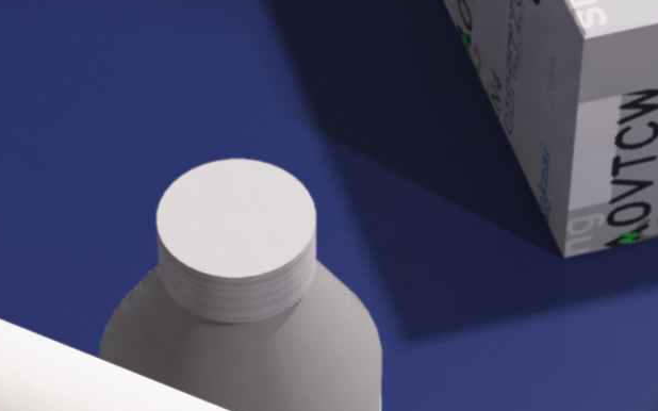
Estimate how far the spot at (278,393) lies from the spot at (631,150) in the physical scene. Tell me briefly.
I'd say 0.17 m.

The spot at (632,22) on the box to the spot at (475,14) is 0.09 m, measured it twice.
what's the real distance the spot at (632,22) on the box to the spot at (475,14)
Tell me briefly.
I'll go with the given 0.09 m.

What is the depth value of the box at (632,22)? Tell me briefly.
It's 0.7 m away.

